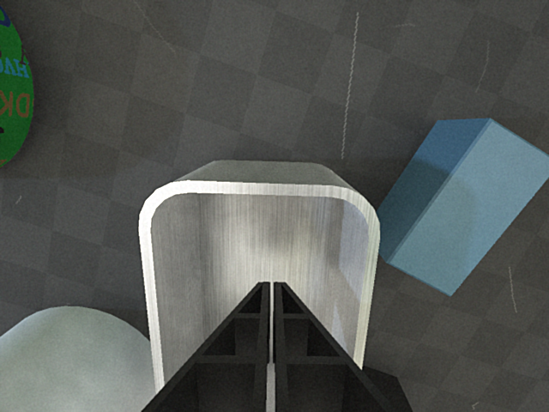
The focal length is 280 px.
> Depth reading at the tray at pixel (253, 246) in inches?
5.1
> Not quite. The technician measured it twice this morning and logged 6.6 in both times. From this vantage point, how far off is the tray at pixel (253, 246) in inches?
6.6
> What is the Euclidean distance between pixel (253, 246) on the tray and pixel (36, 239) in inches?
5.2
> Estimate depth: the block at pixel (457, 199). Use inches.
4.7
